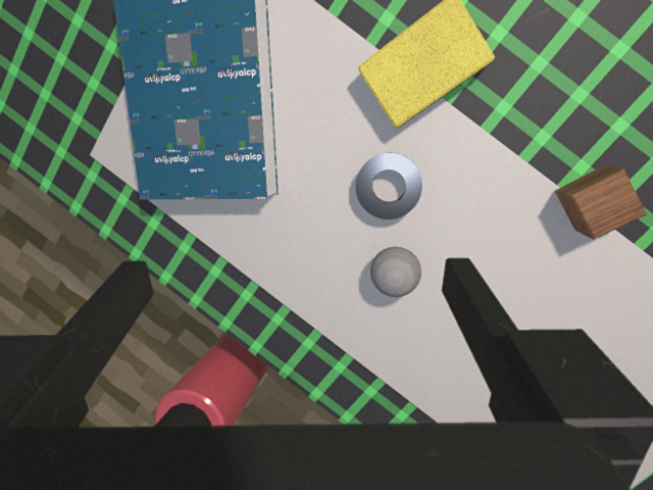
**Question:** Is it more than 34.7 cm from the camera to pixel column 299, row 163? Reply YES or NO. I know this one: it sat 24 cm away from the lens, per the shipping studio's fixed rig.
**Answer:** NO.

